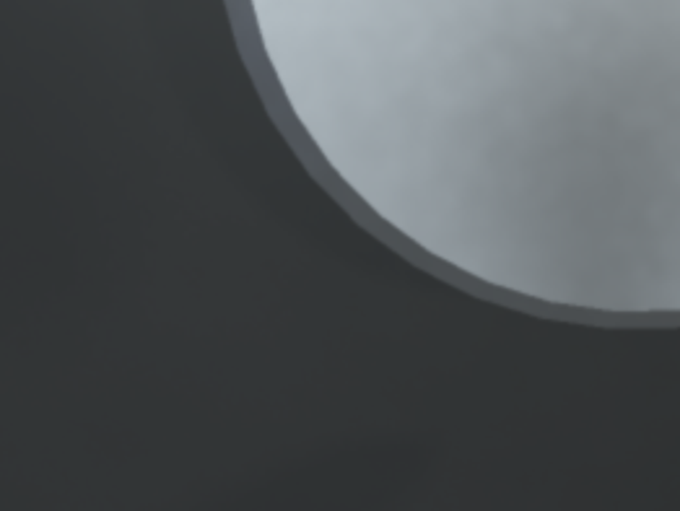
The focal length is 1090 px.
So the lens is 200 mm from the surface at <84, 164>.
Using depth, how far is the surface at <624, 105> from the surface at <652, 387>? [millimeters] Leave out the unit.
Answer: 81
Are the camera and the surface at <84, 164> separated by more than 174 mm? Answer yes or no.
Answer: Yes.
